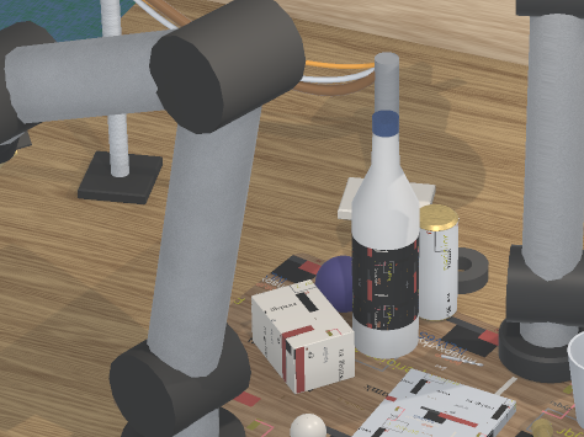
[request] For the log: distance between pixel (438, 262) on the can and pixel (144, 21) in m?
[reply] Roughly 0.82 m.
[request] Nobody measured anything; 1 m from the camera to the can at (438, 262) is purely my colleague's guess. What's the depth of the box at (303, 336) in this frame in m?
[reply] Roughly 3.28 m.
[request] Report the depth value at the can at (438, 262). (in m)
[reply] Roughly 3.36 m.
